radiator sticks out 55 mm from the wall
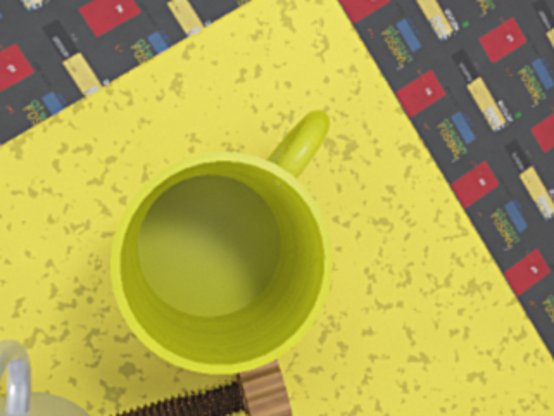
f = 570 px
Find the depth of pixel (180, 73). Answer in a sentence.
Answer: The camera is separated from pixel (180, 73) by 292 mm.
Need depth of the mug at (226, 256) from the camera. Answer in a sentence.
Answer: Seen from the camera, the mug at (226, 256) lies at a depth of 292 mm.
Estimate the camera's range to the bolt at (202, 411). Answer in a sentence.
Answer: The bolt at (202, 411) has a depth from the camera of 263 mm.
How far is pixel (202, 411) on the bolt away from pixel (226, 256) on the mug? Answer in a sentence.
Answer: From pixel (202, 411) on the bolt to pixel (226, 256) on the mug it is 75 mm.
